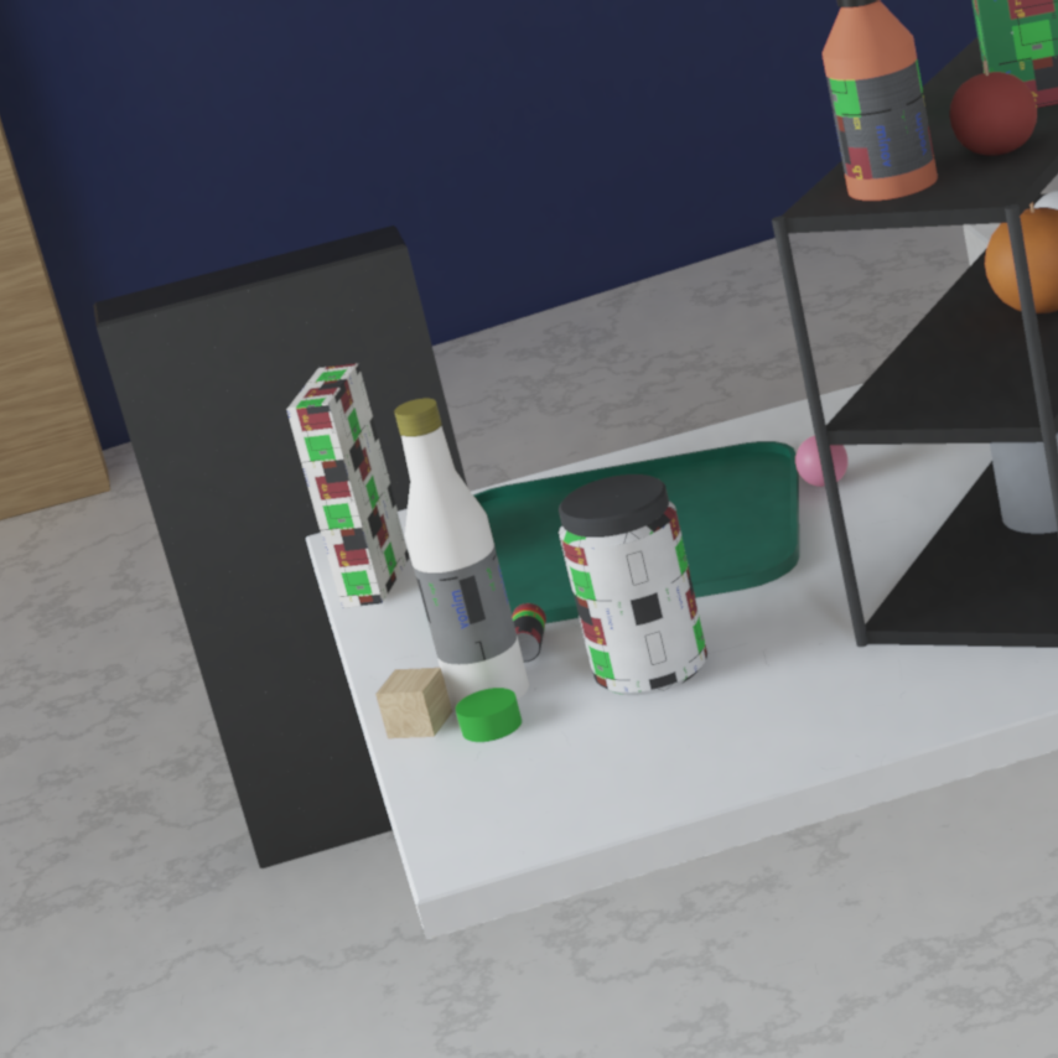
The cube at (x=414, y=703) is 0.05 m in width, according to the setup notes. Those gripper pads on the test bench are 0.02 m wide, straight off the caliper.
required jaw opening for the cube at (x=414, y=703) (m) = 0.05
